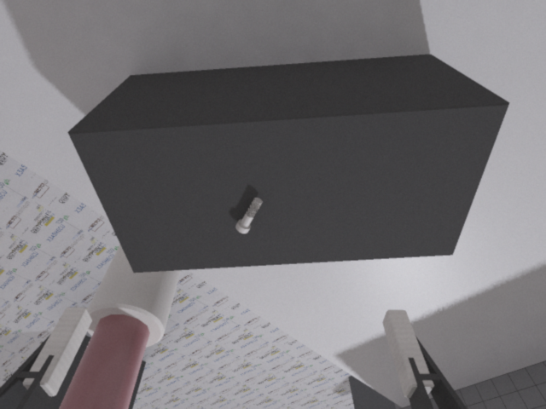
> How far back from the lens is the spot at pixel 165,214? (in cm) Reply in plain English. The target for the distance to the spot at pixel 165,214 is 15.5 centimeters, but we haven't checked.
Somewhere near 18.8 centimeters.
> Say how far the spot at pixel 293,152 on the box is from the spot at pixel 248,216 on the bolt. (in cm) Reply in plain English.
4.3 centimeters or so.
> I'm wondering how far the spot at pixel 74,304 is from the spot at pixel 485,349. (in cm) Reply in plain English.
approx 186.6 centimeters
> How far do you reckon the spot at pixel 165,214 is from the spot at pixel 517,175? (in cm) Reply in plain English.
Roughly 29.2 centimeters.
